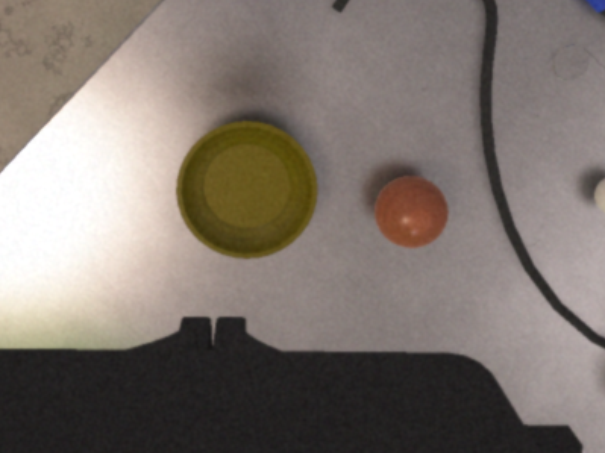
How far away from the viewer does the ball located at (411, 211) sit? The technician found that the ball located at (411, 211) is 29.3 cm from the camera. 29.3 cm
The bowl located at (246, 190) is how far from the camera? 31.3 cm
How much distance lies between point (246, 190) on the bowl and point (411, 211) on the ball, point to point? 7.3 cm
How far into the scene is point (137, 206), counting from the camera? 31.4 cm
